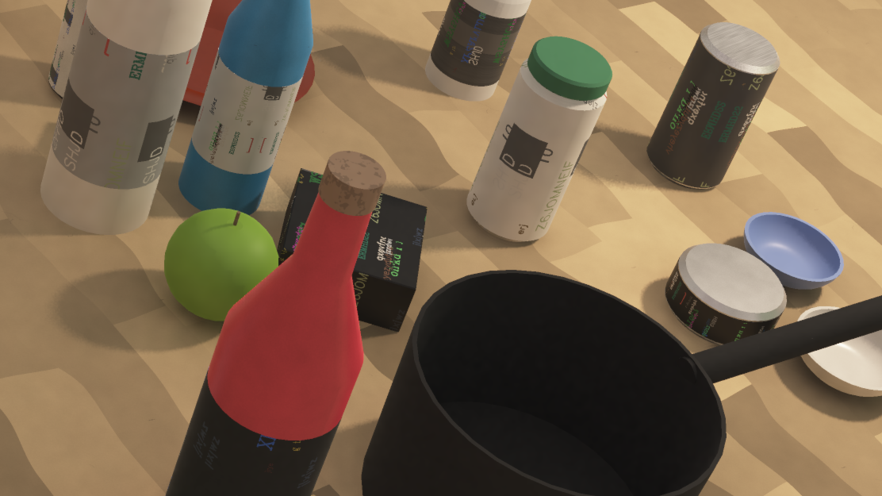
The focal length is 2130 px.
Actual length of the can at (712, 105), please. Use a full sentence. The longest visible dimension of the can at (712, 105) is 13.4 centimeters.
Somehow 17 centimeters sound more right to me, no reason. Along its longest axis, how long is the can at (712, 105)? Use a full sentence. The overall length of the can at (712, 105) works out to 13.4 centimeters.
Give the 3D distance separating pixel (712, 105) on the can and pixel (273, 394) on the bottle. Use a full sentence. The distance from pixel (712, 105) on the can to pixel (273, 394) on the bottle is 66.7 centimeters.
